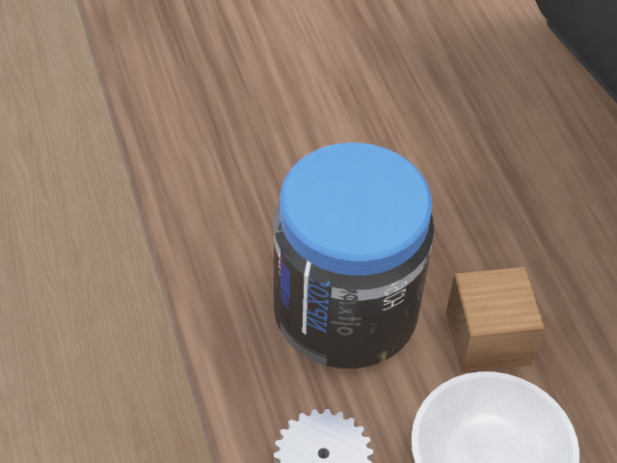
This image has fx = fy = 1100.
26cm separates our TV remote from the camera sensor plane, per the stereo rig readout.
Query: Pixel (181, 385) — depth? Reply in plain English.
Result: 124cm from the camera.
